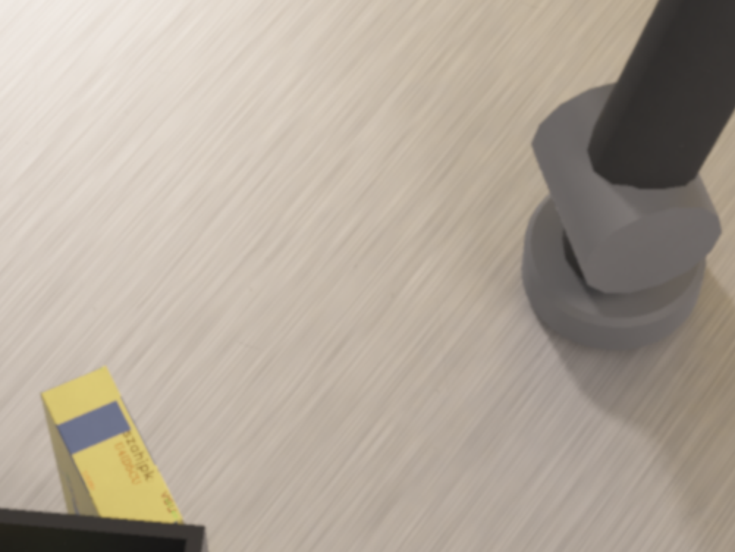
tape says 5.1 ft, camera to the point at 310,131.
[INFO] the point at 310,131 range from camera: 5.1 ft.
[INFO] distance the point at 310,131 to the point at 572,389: 0.8 ft.
